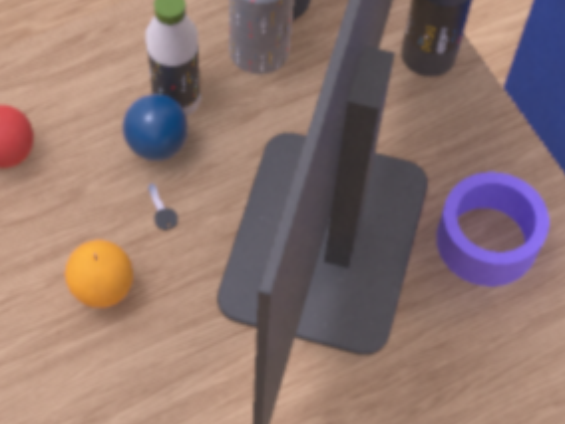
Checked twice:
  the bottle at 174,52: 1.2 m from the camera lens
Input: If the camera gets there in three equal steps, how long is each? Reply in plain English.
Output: That comes to 0.4 m.
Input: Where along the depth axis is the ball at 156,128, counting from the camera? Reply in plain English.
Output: It's 1.214 m away.
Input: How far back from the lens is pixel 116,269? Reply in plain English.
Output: Depth: 1.142 m.
